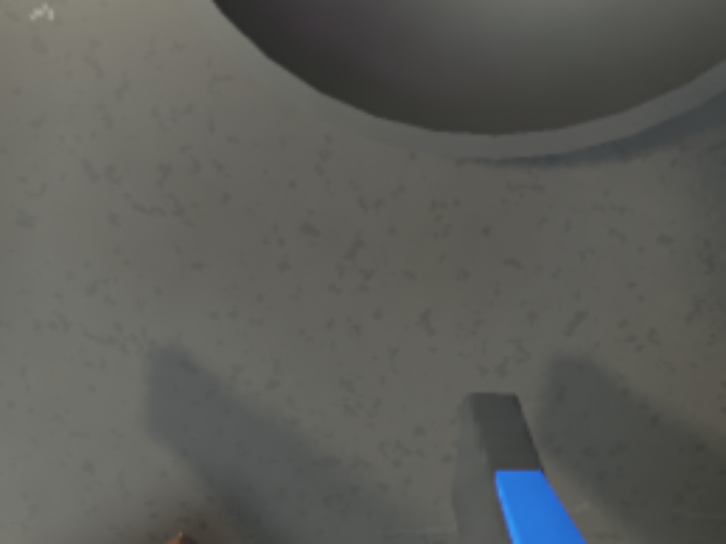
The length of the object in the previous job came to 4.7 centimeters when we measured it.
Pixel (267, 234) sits 14 centimeters from the camera.
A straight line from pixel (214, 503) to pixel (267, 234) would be 5.2 centimeters long.
